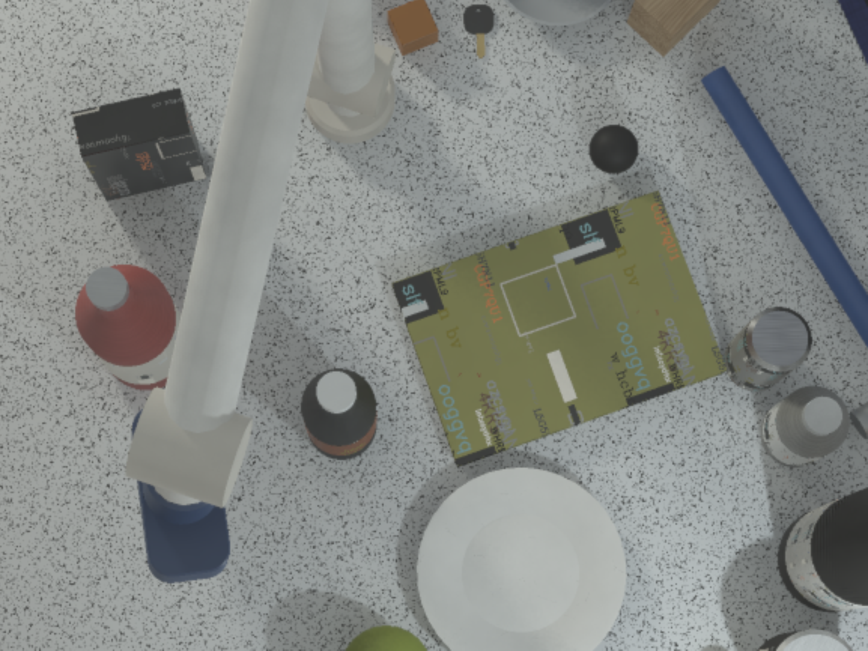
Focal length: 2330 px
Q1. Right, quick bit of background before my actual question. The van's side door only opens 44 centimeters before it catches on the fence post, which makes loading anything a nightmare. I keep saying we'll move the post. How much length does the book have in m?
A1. The overall length of the book works out to 0.24 m.

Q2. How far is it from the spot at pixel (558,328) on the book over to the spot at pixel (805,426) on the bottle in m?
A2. A straight line from the spot at pixel (558,328) on the book to the spot at pixel (805,426) on the bottle would be 0.24 m long.

